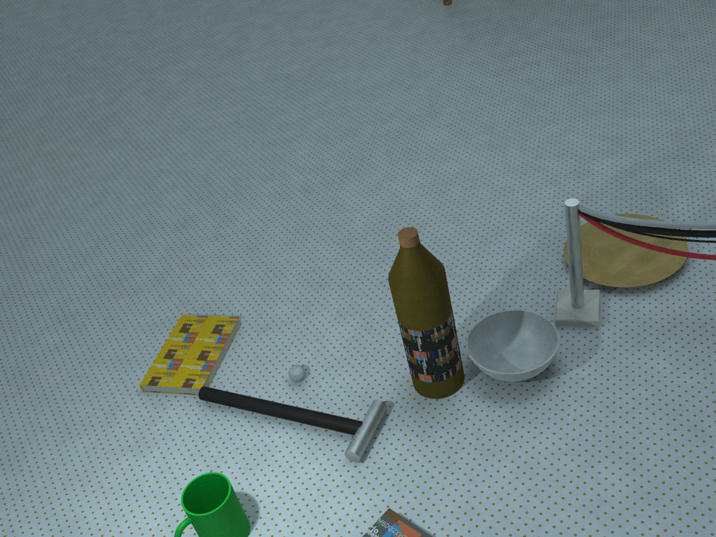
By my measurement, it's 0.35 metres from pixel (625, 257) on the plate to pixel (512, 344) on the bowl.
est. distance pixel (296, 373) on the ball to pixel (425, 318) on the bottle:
0.35 metres
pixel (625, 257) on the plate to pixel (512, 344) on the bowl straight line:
0.35 metres
